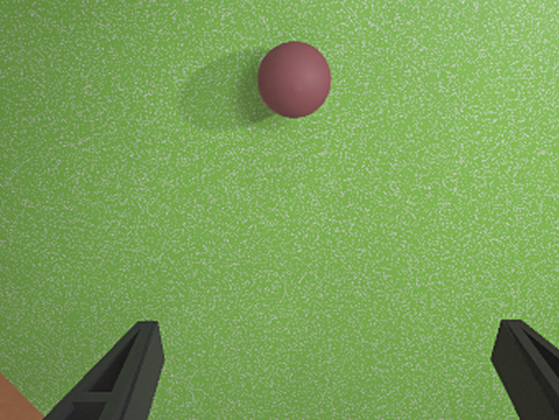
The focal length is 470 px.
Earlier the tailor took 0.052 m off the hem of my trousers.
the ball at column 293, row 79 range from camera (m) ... 0.327
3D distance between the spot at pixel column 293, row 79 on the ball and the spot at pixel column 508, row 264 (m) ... 0.307
